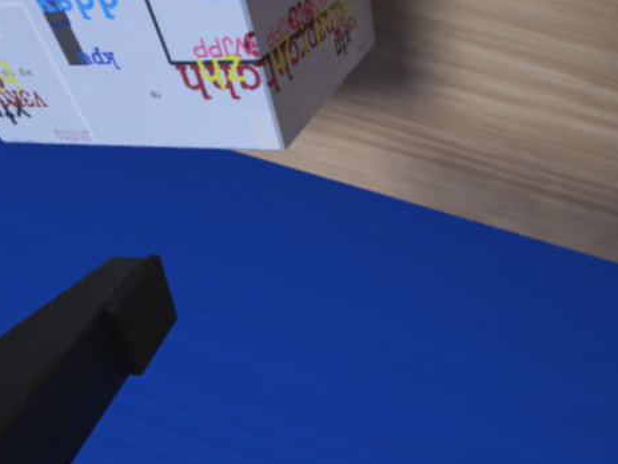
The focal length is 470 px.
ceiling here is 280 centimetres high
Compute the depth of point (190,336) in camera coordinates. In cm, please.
Depth: 47.4 centimetres.
